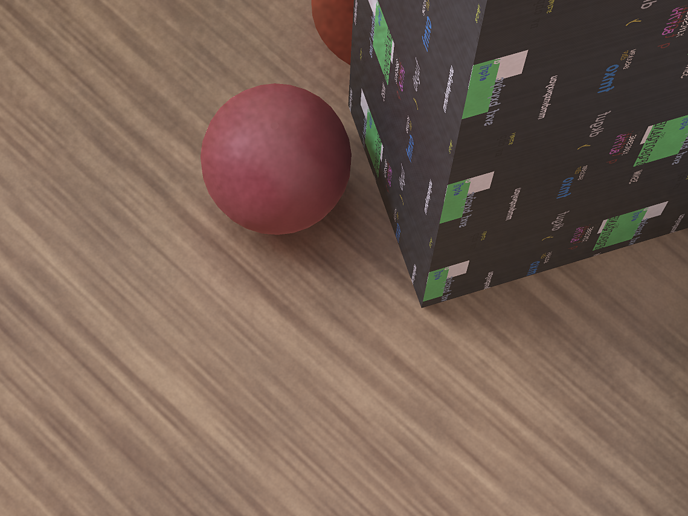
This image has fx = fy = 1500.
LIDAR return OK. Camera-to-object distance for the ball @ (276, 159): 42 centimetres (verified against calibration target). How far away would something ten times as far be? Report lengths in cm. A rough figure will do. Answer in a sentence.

That would be 420 centimetres.

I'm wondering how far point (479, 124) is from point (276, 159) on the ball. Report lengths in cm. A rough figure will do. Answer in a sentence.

A straight line from point (276, 159) on the ball to point (479, 124) would be 10 centimetres long.

